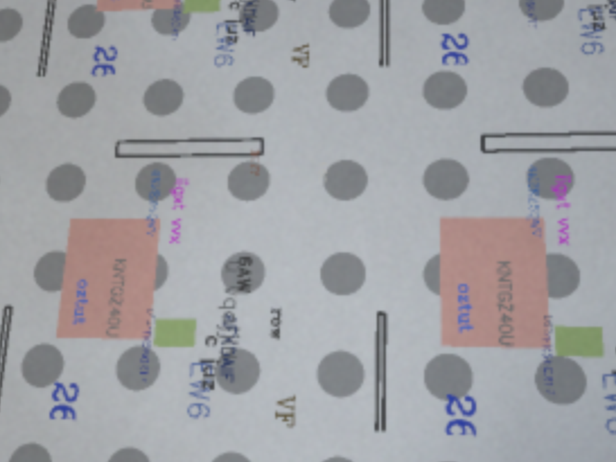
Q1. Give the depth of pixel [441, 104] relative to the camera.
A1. The depth is 28.8 cm.

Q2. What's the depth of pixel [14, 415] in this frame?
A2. About 25.1 cm from the camera.

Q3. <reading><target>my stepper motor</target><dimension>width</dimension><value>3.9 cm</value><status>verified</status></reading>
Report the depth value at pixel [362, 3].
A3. 30.9 cm.

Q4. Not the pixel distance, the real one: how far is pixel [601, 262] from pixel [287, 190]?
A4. Looks like 12.5 cm.

